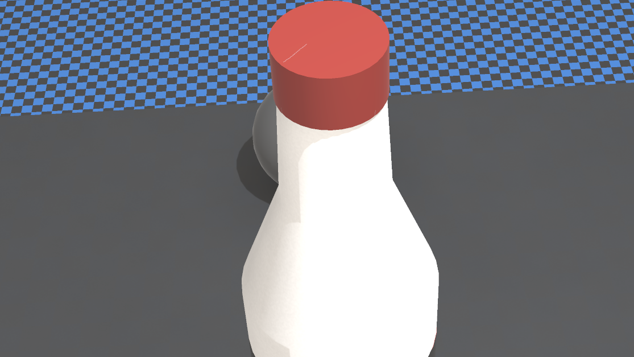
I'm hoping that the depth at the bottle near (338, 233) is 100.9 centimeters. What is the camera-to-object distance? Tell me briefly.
The depth is 31.8 centimeters.

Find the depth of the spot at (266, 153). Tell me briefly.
The spot at (266, 153) sits about 54.2 centimeters away.

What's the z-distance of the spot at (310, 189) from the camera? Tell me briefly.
Roughly 30.9 centimeters.

